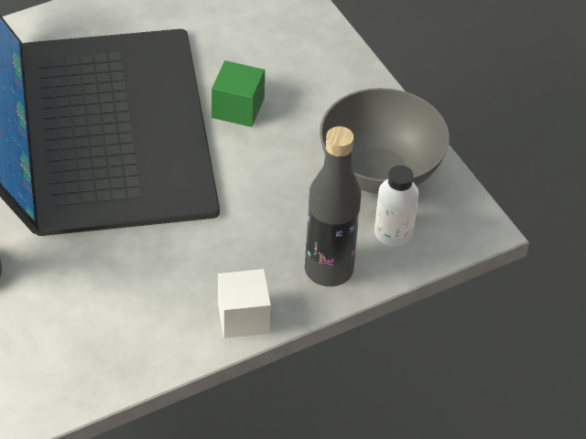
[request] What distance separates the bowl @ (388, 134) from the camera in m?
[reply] 2.2 metres
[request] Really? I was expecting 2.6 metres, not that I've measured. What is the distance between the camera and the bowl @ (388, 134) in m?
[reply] 2.2 metres
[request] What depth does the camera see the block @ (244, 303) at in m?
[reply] 1.9 metres
